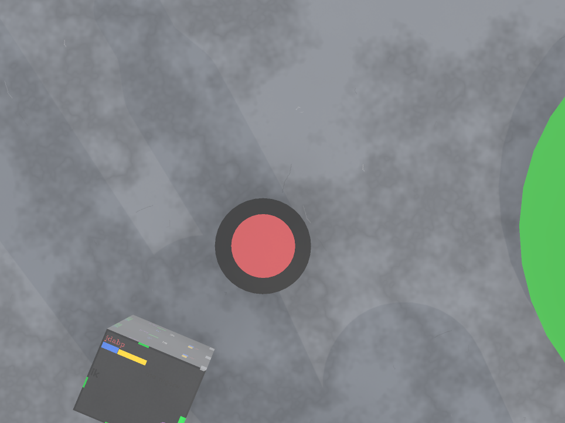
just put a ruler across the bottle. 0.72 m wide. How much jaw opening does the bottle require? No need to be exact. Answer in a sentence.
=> Roughly 0.05 m. The 0.72 m figure must have the wrong number or unit.
